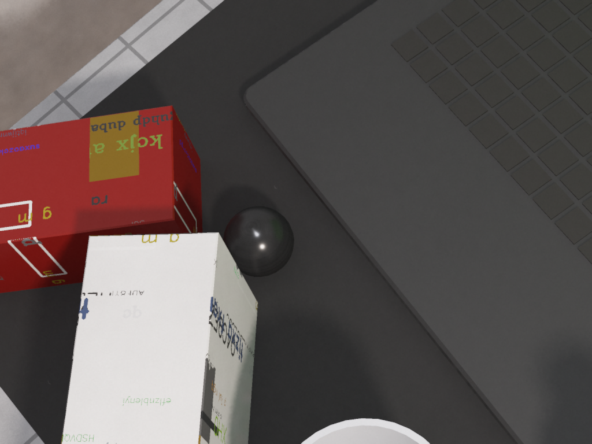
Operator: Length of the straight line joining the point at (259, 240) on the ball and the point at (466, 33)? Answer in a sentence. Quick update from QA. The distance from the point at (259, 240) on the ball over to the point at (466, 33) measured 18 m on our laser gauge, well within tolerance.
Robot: Roughly 18.4 centimeters. The 18 m figure must have the wrong number or unit.
